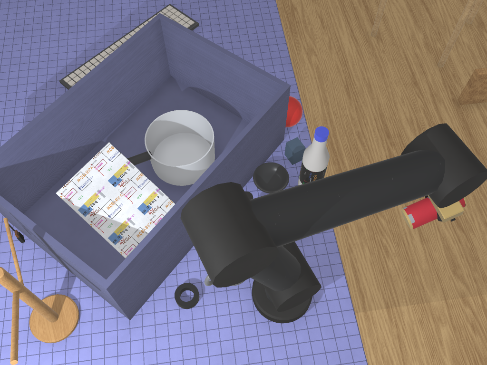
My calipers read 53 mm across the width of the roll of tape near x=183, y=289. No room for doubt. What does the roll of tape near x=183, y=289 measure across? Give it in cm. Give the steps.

Actual size ≈ 5.3 cm (from the question)
So the width is 5.3 cm.
